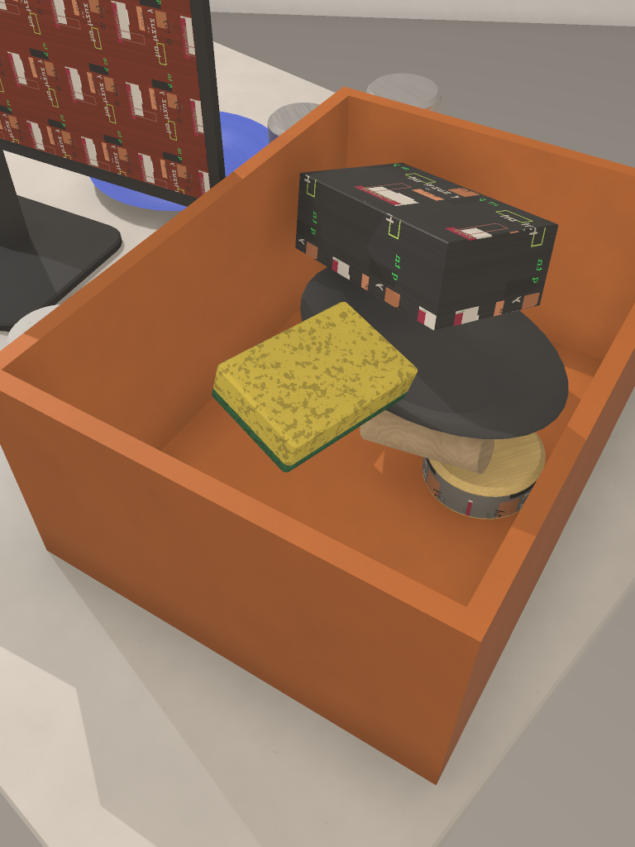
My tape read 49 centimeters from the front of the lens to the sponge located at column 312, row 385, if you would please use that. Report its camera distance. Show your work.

Distance ≈ 49.0 cm (given)
So the depth is 49.0 cm.
